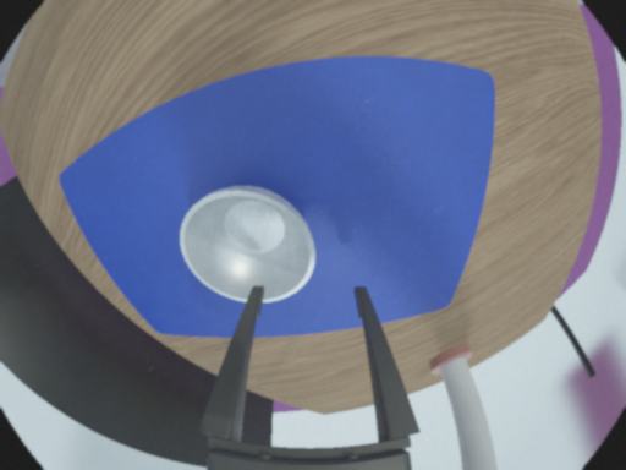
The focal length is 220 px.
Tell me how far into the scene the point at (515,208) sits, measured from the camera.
0.16 m.
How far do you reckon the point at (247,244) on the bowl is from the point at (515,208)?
0.261 m.
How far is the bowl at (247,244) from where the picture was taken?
0.163 m.
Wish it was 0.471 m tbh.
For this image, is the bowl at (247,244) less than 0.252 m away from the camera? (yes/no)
Yes.
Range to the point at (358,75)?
0.105 m.
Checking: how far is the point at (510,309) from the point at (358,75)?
0.437 m.
